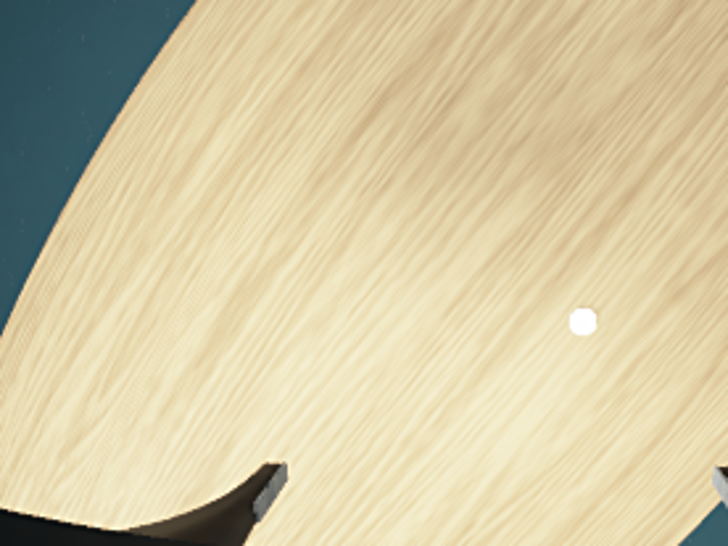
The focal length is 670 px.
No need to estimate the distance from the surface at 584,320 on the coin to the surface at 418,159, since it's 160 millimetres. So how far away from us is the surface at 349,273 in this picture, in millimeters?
470 millimetres
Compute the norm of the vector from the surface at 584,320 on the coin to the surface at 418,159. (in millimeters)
160 millimetres
